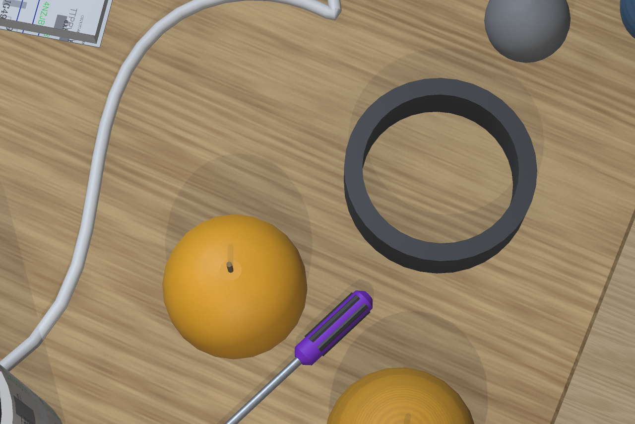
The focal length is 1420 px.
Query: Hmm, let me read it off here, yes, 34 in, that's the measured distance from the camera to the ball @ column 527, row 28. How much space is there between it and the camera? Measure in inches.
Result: That's 34 in.
